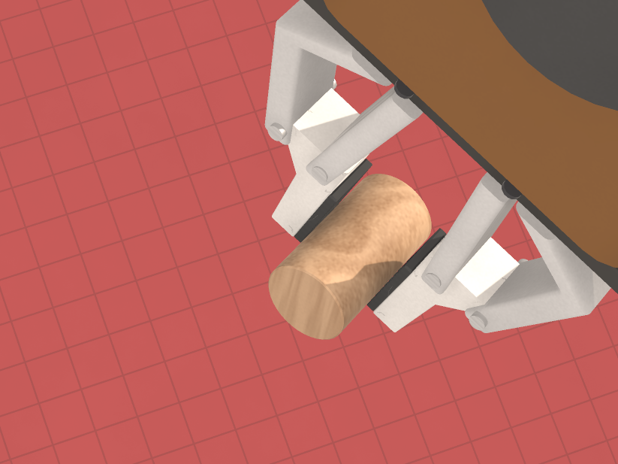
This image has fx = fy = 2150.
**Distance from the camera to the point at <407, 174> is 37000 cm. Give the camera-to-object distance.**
Roughly 154.2 cm. The 37000 cm figure must have the wrong number or unit.

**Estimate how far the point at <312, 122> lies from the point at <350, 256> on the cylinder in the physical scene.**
3.8 cm

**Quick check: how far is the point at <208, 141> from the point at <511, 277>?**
100.4 cm

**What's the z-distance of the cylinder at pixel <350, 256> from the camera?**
55 cm

